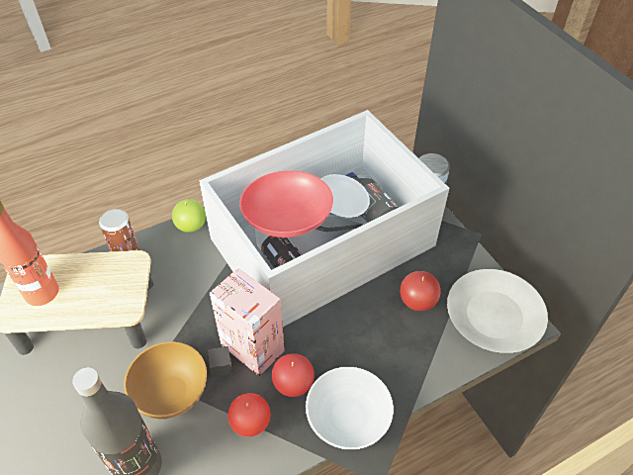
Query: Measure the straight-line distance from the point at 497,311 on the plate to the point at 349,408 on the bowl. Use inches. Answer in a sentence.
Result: Measured in 3D, the distance from the point at 497,311 on the plate to the point at 349,408 on the bowl is 13.6in.
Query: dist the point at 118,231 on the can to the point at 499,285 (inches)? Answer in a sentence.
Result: Between the point at 118,231 on the can and the point at 499,285, the distance is 28.5in.
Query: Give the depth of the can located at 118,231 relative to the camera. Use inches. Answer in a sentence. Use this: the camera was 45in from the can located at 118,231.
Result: The can located at 118,231 sits 45in from the camera.
